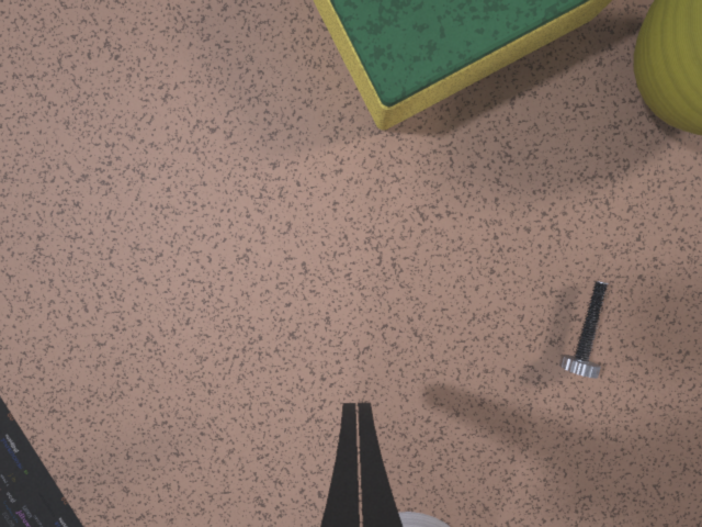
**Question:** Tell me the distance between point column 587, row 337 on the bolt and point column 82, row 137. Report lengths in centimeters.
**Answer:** approx. 23cm

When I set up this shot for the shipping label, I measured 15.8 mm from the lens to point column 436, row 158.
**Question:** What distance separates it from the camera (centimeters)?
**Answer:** About 15.8cm, going by the photo. Is 15.8 mm a typo?

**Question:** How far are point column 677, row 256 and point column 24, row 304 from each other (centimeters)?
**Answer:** approx. 28.6cm

